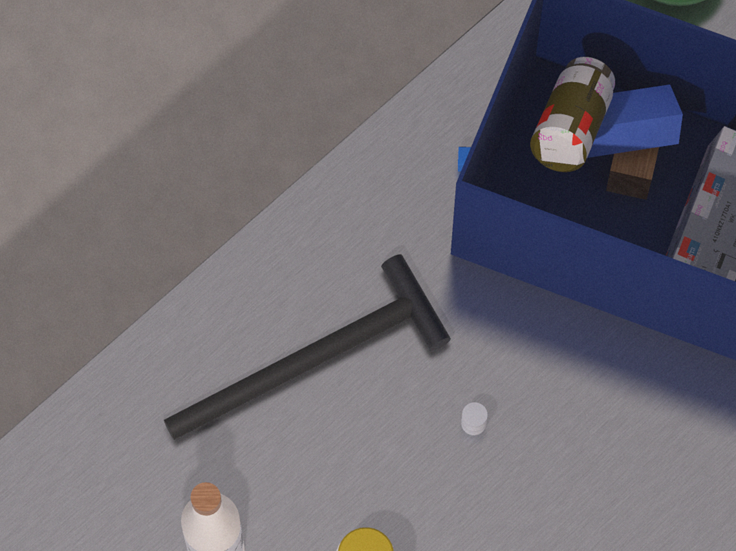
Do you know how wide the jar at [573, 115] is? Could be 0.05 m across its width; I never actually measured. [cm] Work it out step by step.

Distance ≈ 312.0 cm
Edges: (547, 102), (599, 125)
Apparent span = √((599 - 547)² + (125 - 102)²) = 57 px
Focal length ≈ 2950 px
Actual span = distance · apparent span / focal length = 312.0 · 57 / 2950 = 6.0 cm
